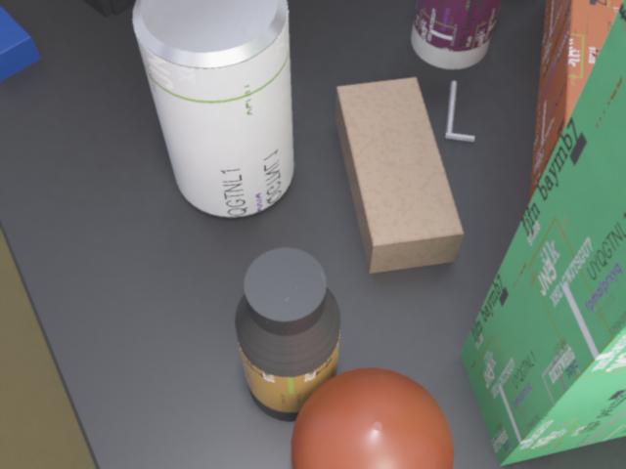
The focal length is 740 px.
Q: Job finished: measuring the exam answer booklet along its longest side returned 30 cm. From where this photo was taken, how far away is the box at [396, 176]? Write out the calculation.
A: True size ≈ 10.6 cm
Endpoints: (378, 82), (419, 266)
Apparent size = √((419 - 378)² + (266 - 82)²) = 189 px
Depth = focal length · true size / apparent size = 740 · 10.6 / 189 = 41.5 cm
